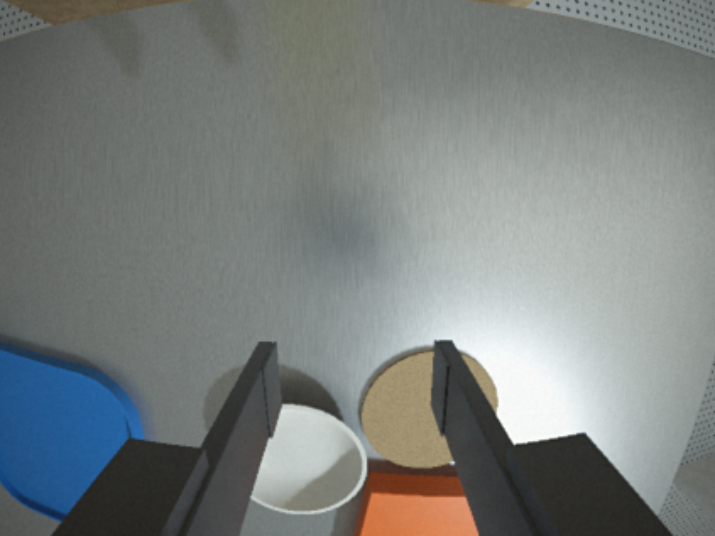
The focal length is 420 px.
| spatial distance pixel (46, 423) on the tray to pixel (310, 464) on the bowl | 22.8 centimeters |
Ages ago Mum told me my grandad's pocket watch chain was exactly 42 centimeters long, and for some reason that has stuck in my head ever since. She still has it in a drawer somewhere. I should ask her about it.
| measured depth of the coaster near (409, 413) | 26.9 centimeters |
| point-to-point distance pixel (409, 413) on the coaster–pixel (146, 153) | 24 centimeters |
